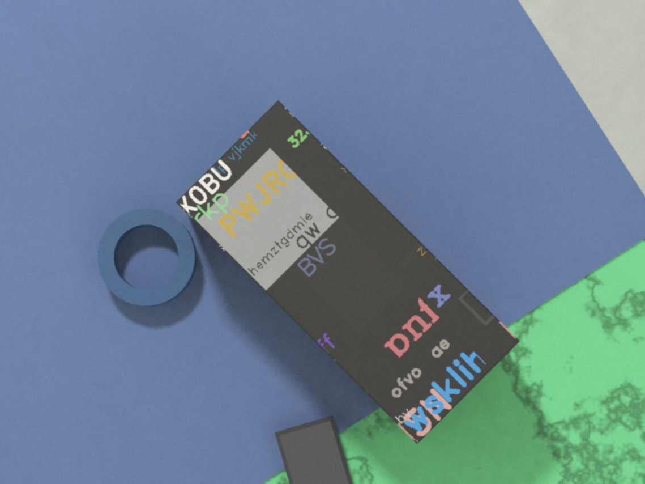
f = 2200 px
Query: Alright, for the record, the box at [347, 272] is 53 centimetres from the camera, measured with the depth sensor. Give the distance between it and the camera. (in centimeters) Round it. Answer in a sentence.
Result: That's given as 53 centimetres.
